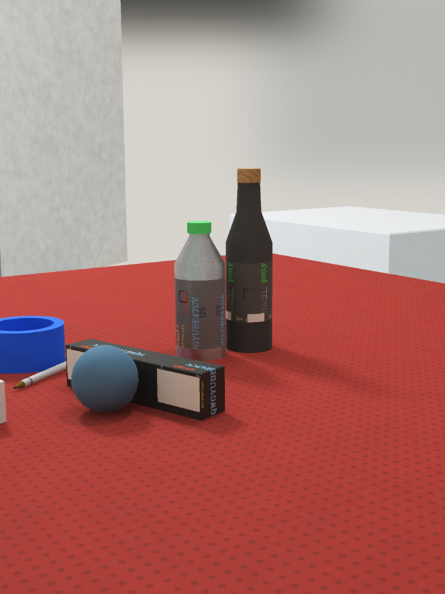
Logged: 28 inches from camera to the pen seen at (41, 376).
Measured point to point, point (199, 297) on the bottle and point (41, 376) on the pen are 6.1 inches apart.
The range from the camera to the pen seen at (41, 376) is 28 inches.
